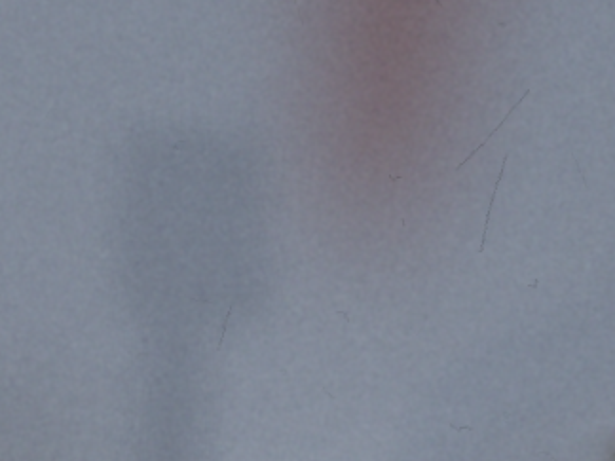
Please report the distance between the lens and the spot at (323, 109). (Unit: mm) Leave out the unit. 187
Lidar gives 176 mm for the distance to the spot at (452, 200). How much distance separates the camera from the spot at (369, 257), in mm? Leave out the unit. 171
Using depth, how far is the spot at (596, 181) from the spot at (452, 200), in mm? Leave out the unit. 31
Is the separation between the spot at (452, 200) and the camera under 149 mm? no
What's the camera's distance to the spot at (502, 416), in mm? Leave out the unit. 156
